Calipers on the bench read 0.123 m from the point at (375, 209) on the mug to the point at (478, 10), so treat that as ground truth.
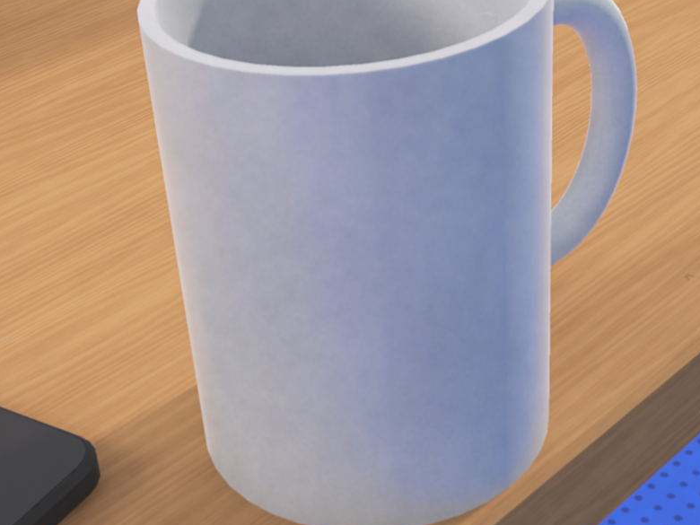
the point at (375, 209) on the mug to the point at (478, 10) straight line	0.123 m
